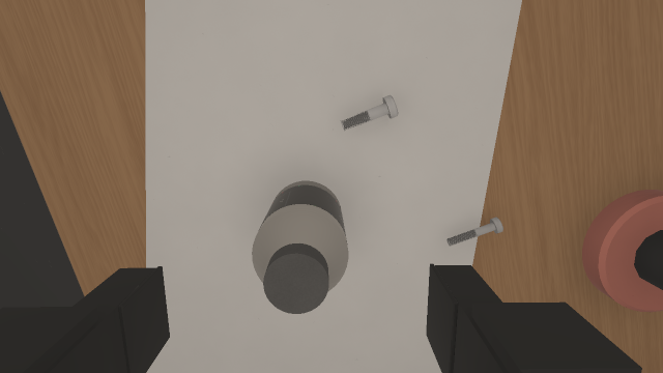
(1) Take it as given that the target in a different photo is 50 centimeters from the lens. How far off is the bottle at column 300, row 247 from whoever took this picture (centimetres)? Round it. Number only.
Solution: 18
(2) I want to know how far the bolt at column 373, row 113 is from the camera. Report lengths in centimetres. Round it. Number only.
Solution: 26
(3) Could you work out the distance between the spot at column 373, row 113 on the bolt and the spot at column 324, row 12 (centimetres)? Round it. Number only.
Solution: 7
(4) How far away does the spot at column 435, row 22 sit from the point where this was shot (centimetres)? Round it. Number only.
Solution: 26
